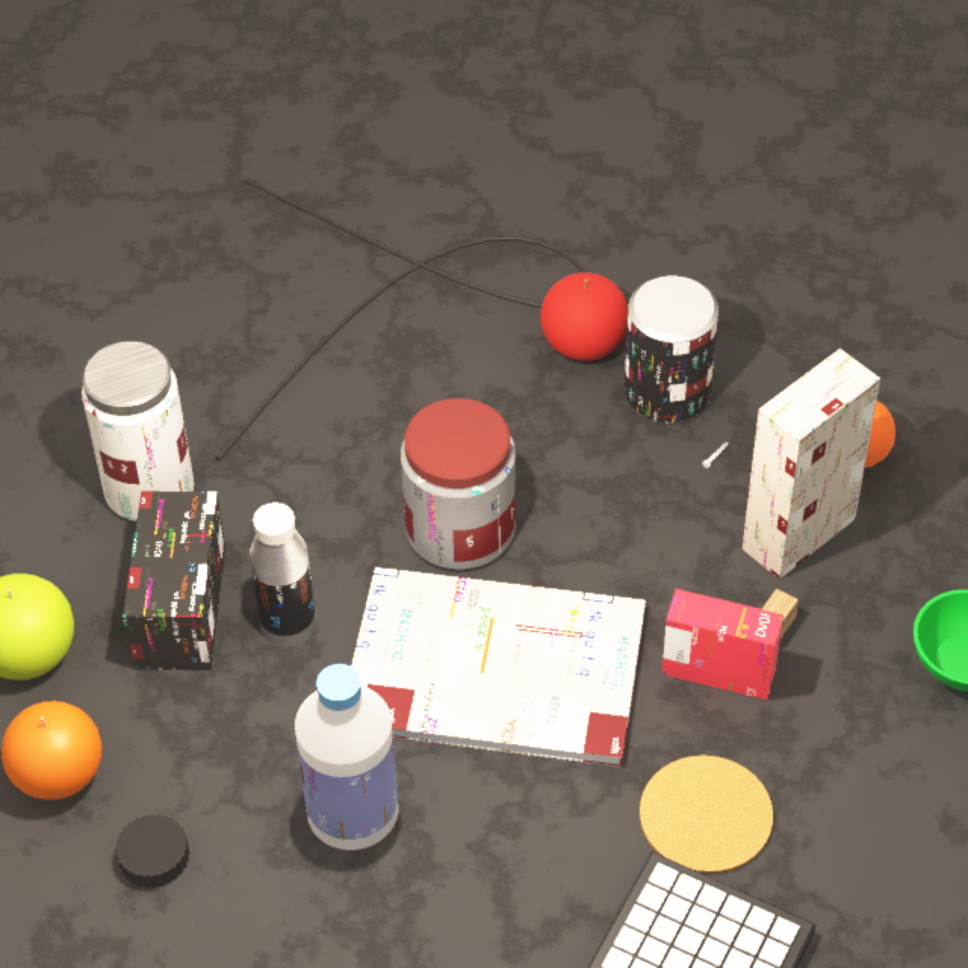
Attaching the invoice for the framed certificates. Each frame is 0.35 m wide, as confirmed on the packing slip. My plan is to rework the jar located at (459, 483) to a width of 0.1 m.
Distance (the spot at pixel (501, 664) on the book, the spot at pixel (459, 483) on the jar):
0.14 m
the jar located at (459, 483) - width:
0.09 m
